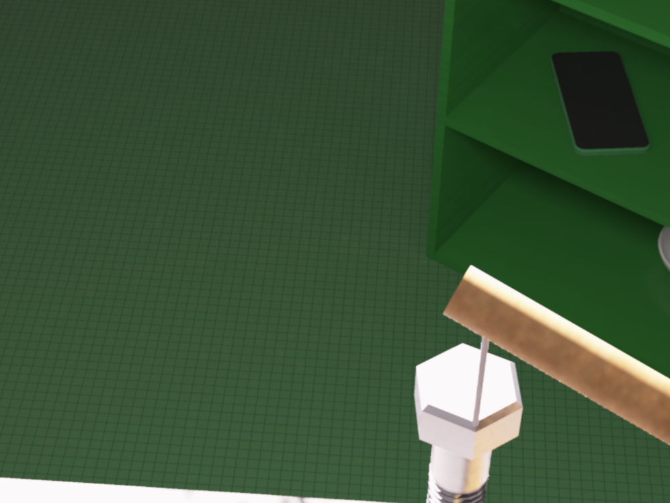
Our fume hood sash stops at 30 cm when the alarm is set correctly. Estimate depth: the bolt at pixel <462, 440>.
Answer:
35.5 cm
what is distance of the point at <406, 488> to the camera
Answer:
134.6 cm
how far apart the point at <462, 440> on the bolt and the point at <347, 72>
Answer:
146.1 cm
